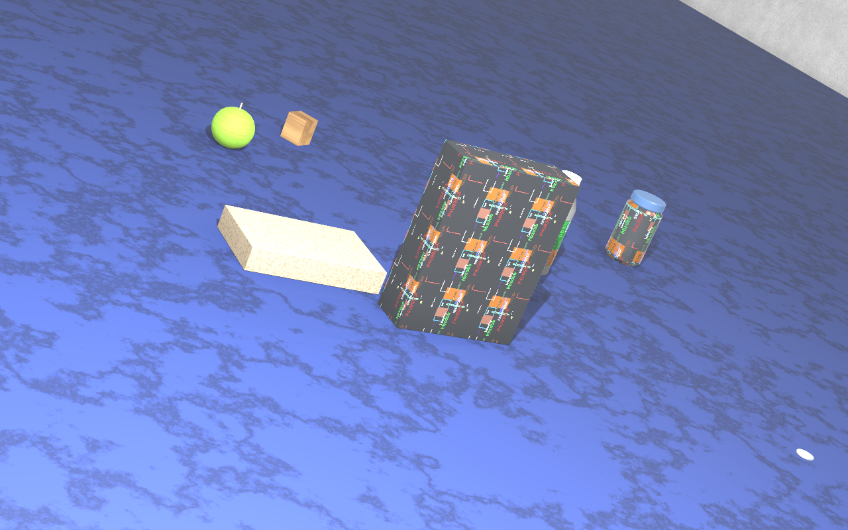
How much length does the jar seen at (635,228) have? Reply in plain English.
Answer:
The overall length of the jar seen at (635,228) works out to 0.12 metres.
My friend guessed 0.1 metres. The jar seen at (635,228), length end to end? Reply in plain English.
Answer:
The longest visible dimension of the jar seen at (635,228) is 0.12 metres.
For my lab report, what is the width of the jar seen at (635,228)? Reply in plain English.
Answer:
In reality, the jar seen at (635,228) is 0.06 metres wide.
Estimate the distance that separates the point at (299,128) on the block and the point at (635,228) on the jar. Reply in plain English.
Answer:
Taking depth into account, the point at (299,128) on the block and the point at (635,228) on the jar are 0.54 metres apart.
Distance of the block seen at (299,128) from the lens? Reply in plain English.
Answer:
The camera sees the block seen at (299,128) at a depth of 2.11 metres.
